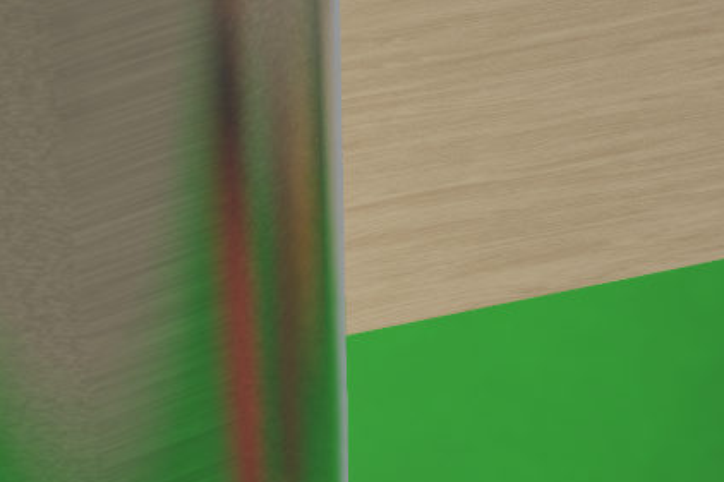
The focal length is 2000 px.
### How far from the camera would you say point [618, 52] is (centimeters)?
Approximately 202.6 centimeters.

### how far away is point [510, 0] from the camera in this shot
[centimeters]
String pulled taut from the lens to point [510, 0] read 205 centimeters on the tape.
205 centimeters.

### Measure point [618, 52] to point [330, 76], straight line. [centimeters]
Approximately 176 centimeters.

